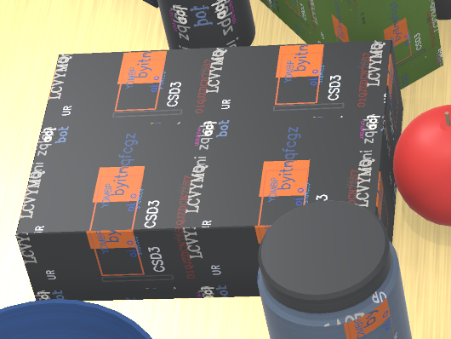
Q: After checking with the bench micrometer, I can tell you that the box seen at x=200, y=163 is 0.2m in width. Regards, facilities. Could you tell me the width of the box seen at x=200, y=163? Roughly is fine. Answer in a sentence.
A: The true width of the box seen at x=200, y=163 is 0.2m.
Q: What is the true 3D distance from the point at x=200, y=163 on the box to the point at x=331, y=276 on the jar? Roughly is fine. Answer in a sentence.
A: The vector from the point at x=200, y=163 on the box to the point at x=331, y=276 on the jar has a length of 0.2m.
